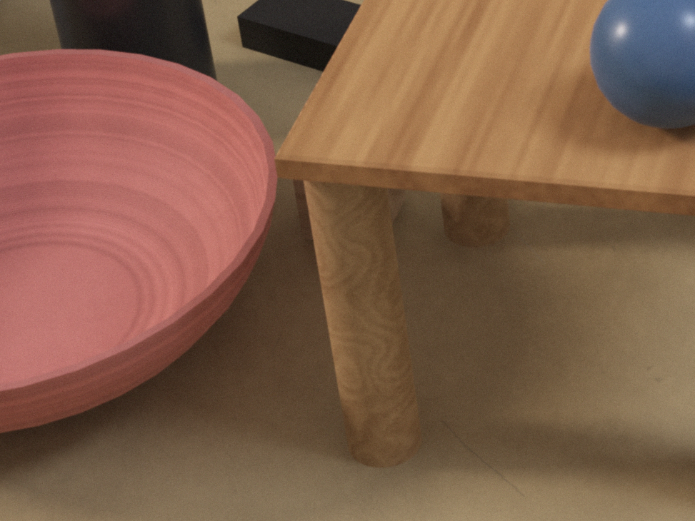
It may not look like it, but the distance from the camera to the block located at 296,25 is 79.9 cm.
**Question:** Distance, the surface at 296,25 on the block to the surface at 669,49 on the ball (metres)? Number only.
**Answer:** 0.297

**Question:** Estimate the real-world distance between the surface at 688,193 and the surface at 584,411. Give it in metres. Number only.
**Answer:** 0.125

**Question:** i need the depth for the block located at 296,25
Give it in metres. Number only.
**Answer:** 0.799

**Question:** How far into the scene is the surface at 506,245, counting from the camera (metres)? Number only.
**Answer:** 0.702

